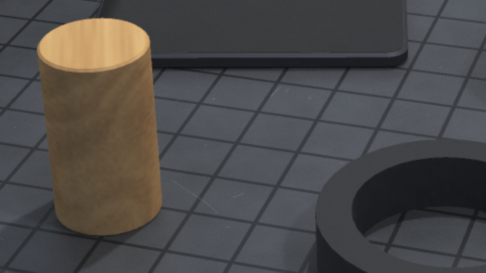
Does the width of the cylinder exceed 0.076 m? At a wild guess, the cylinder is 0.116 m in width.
No.
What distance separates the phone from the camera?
0.811 m.
